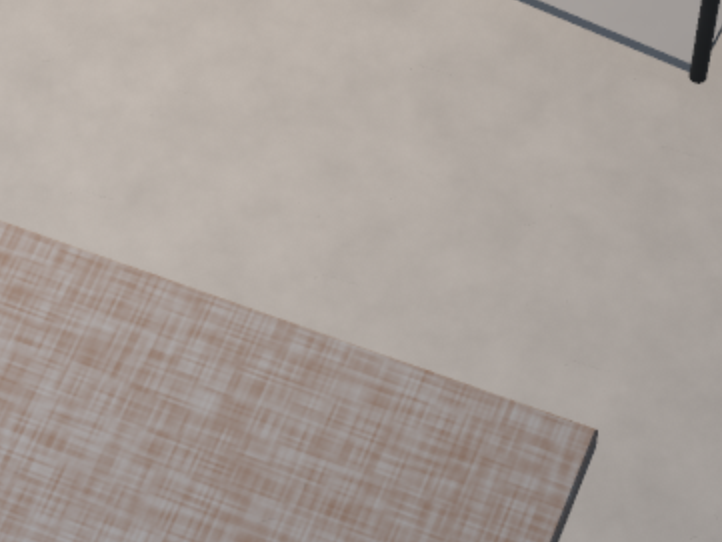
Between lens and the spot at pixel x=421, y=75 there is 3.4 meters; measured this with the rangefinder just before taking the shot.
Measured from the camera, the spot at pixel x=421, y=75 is 3.4 meters away.
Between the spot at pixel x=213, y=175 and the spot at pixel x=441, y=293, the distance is 0.27 meters.
